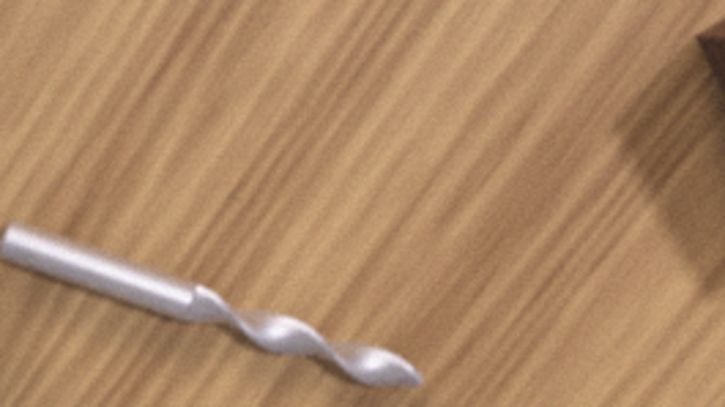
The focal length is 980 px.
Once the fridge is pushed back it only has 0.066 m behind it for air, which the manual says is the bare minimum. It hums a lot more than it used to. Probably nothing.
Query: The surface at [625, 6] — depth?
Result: 0.177 m.
